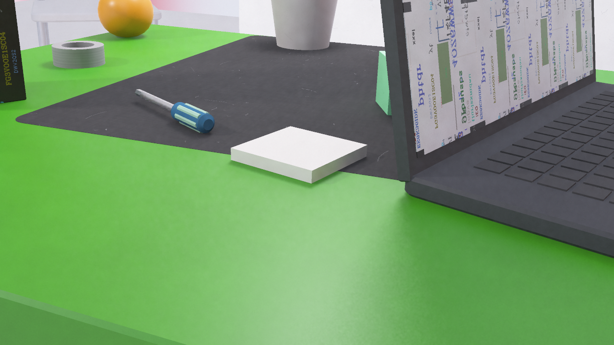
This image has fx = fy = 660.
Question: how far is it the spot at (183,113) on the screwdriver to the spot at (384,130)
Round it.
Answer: 15 centimeters

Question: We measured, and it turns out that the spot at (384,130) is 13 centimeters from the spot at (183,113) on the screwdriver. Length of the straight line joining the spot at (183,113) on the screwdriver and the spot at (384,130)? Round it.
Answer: 13 centimeters

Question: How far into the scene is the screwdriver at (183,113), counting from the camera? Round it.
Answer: 42 centimeters

